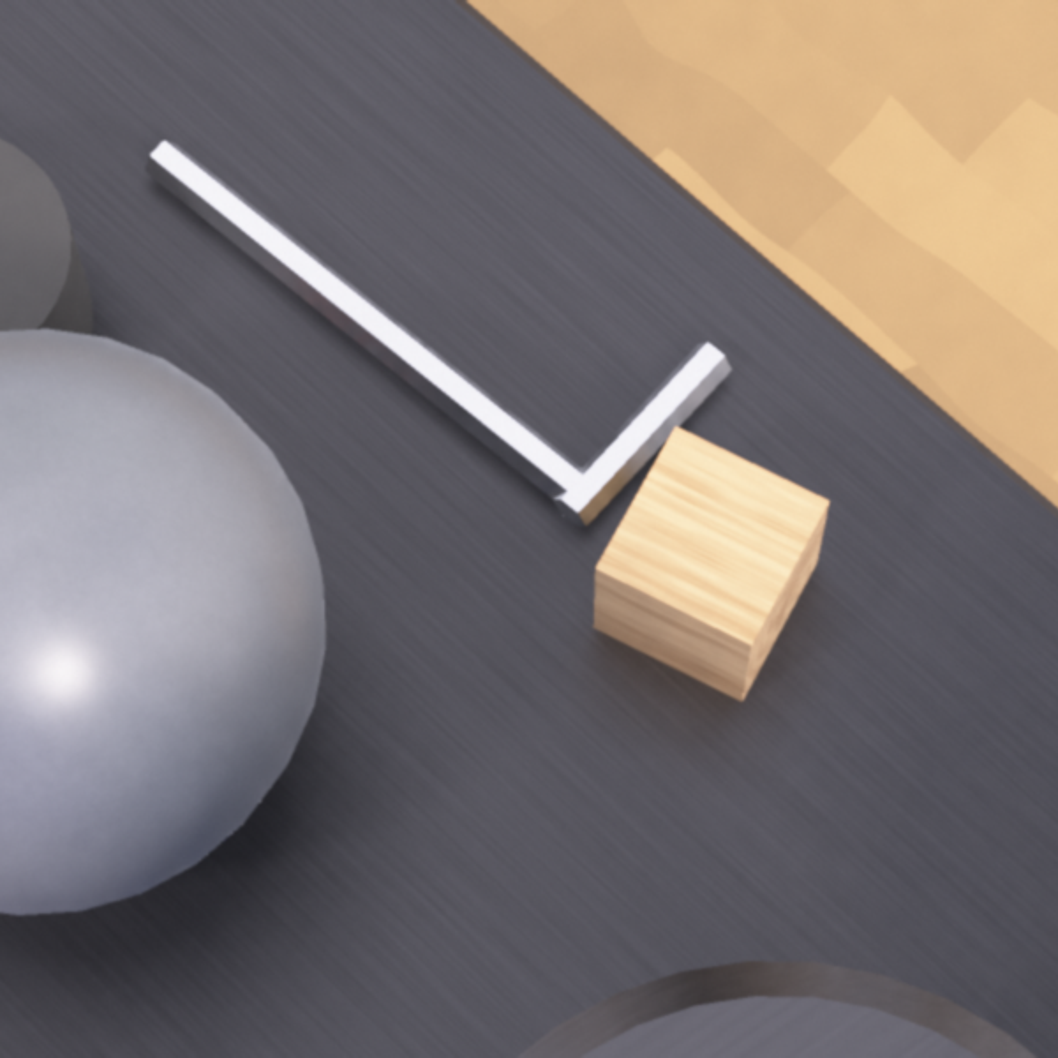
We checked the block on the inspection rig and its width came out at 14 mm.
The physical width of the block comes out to 14 mm.
